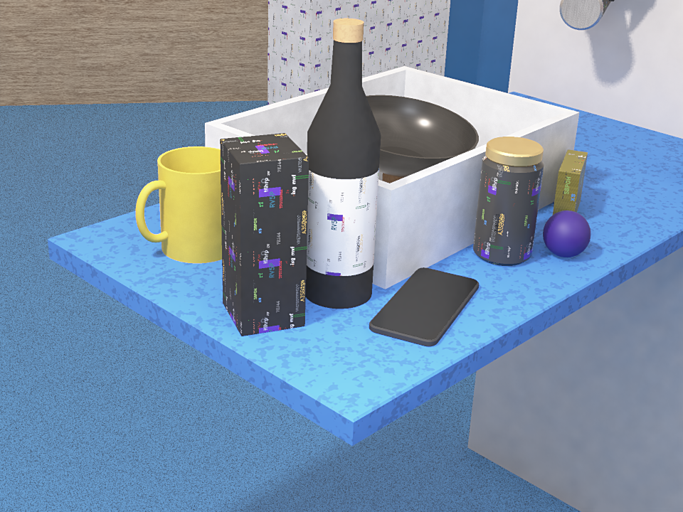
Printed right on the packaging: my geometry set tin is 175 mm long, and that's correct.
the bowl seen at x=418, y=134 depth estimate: 1391 mm
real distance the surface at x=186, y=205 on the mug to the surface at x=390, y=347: 296 mm
